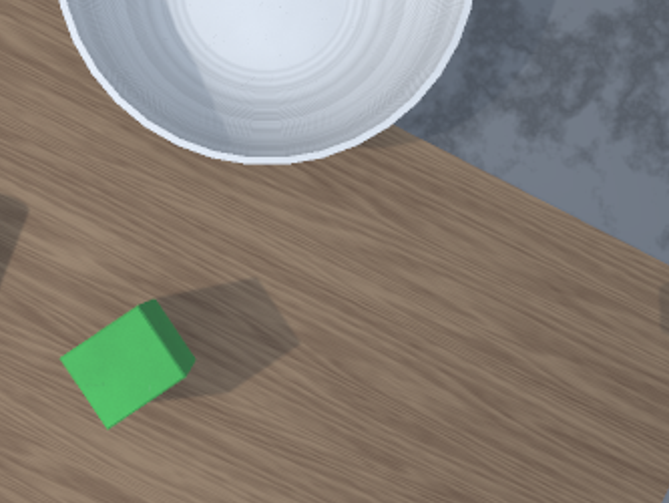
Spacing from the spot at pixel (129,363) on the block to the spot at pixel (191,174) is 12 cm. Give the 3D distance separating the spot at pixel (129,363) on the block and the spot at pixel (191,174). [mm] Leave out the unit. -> 120
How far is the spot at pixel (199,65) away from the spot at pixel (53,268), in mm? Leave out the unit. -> 140
